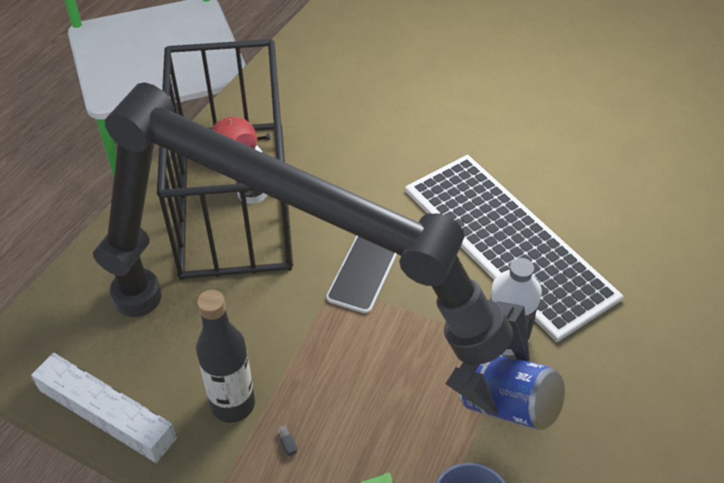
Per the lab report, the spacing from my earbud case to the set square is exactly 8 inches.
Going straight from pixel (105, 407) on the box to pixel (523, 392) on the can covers 21 inches.
